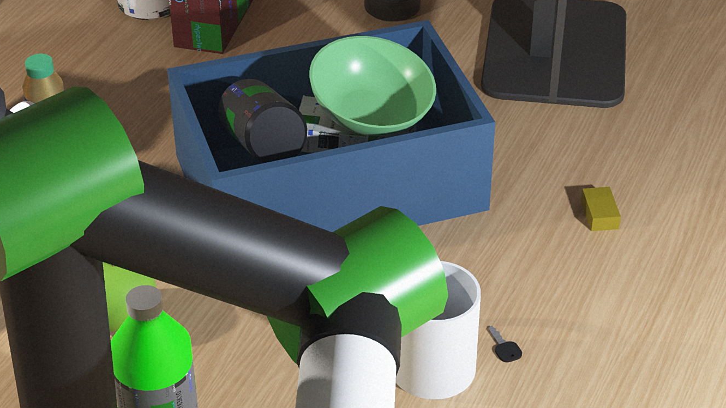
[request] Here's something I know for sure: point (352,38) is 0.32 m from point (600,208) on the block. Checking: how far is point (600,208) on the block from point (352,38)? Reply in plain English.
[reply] Between point (600,208) on the block and point (352,38), the distance is 0.32 m.
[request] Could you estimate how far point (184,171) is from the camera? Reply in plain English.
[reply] The z-distance from the camera to point (184,171) is 1.66 m.
